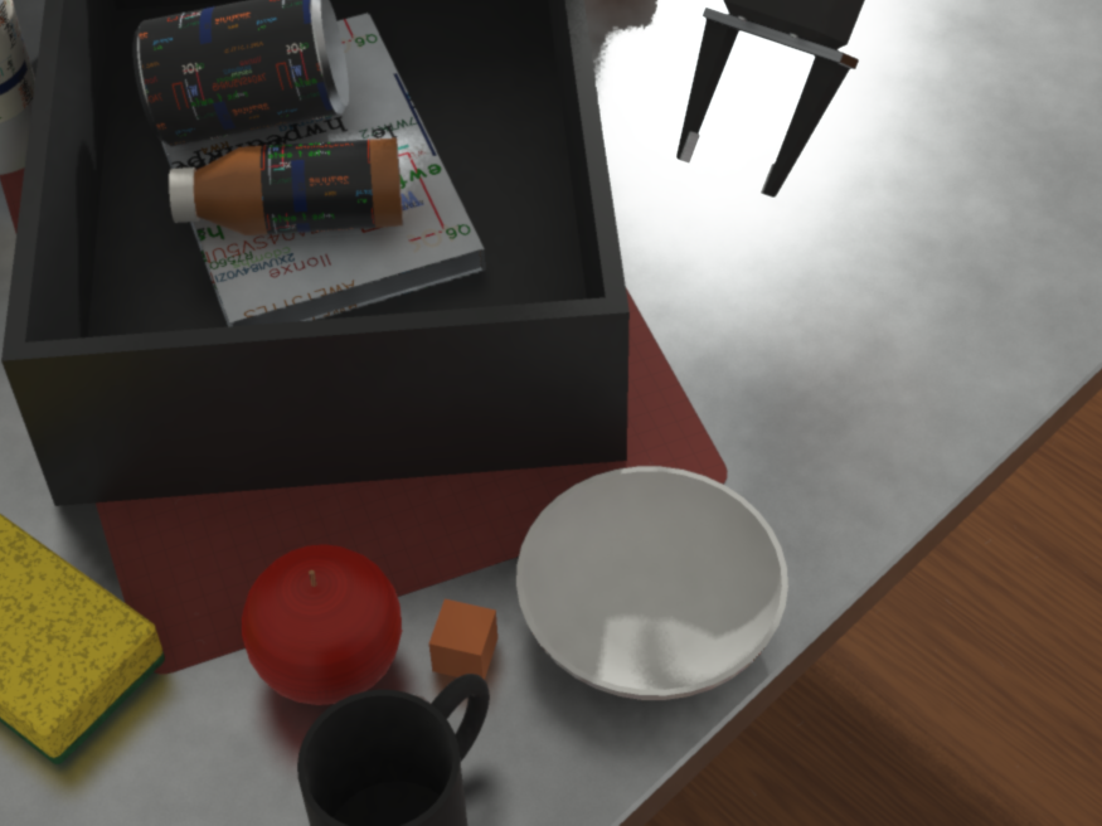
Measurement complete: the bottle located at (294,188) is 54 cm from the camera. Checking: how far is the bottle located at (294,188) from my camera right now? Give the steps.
Distance = 54.0 cm (as stated)
Answer: 54.0 cm
